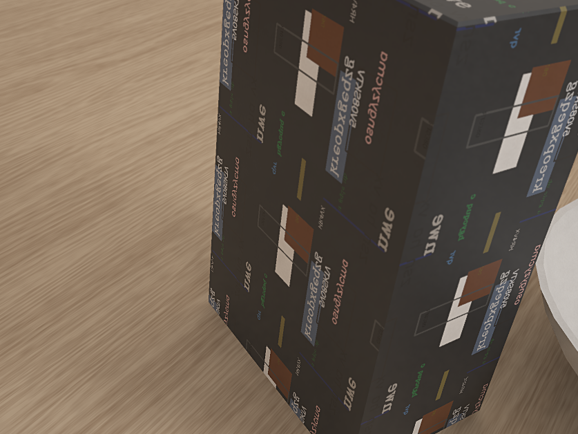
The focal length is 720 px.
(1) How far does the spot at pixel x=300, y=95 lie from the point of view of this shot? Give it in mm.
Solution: 204 mm.
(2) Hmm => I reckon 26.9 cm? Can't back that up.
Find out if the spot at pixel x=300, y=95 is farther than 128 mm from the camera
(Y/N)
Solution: Y.
